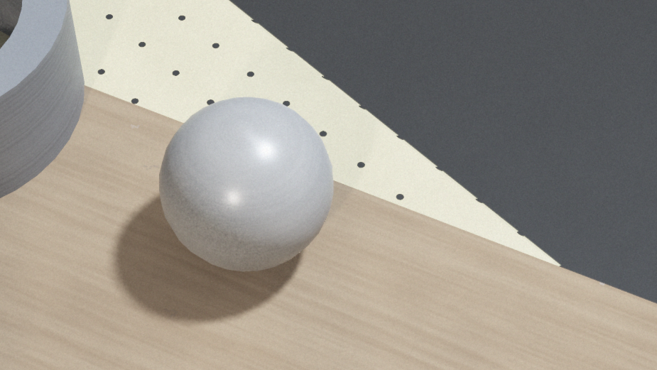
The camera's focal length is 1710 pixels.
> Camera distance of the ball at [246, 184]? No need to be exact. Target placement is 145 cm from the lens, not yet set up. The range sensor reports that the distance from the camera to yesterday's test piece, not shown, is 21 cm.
I'd say 53 cm.
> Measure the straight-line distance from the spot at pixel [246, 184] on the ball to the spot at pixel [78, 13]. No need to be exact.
roughly 15 cm
